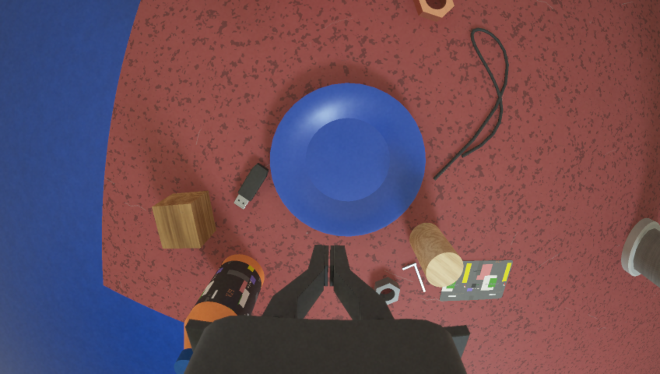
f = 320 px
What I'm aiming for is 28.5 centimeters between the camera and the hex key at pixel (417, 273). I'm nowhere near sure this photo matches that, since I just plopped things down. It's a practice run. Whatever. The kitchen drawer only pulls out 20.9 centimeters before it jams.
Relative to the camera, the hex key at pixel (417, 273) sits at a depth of 32.9 centimeters.
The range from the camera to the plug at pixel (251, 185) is 30.1 centimeters.
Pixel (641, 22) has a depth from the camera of 24 centimeters.
